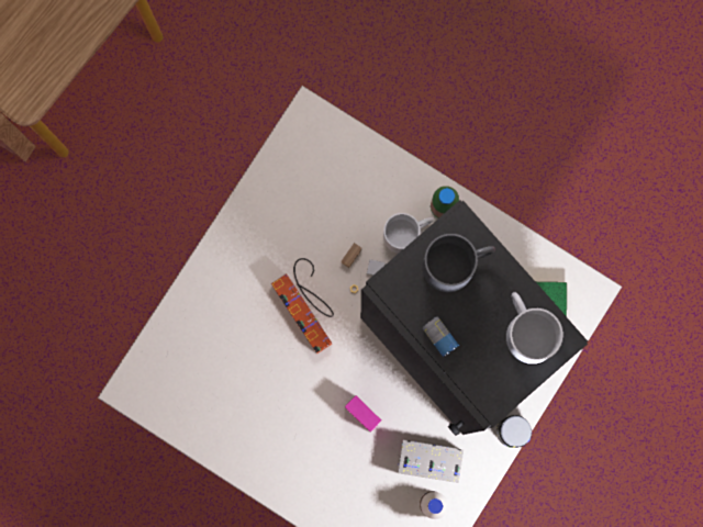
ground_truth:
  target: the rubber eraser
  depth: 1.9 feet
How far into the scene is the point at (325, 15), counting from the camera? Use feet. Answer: 14.3 feet
